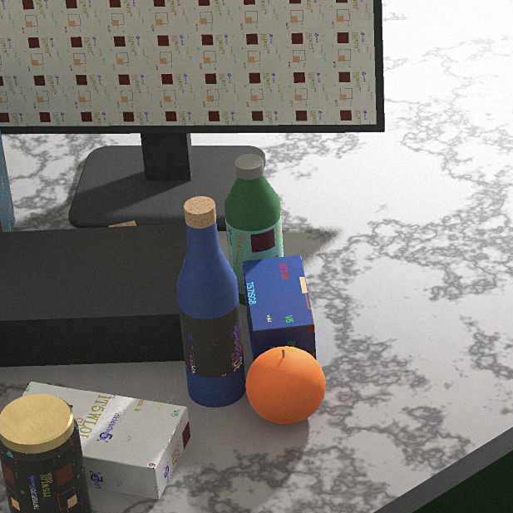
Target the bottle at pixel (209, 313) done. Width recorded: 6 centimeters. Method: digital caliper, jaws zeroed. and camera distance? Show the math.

True span: about 6.0 cm (from the question)
Endpoints: (179, 304), (238, 298)
Apparent span = sqrt((238 - 179)^2 + (304 - 298)^2) = 59 px
Focal length: about 1890 px
Depth = focal length * true span / apparent span = 1890 * 6.0 / 59 = 192.2 cm
